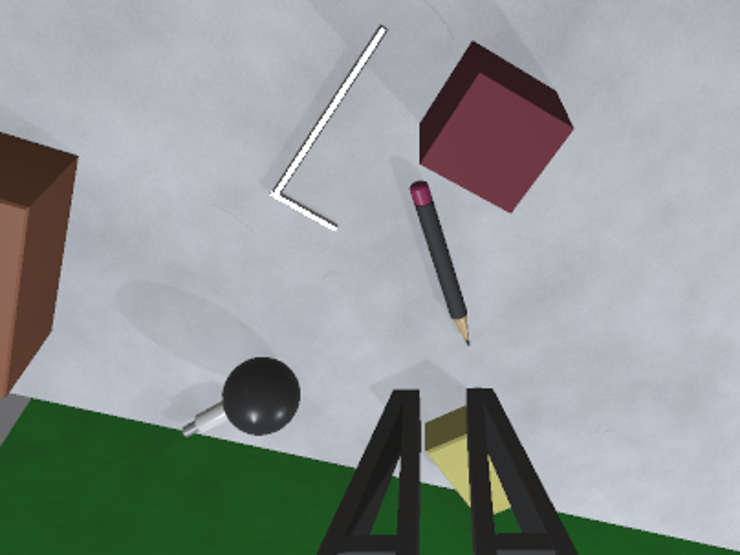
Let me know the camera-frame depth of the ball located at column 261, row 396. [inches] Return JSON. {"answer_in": 13.4}
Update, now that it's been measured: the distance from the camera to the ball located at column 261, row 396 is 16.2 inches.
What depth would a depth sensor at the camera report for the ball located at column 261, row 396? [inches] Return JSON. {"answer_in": 16.2}
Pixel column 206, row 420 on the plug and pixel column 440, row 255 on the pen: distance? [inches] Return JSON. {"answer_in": 7}
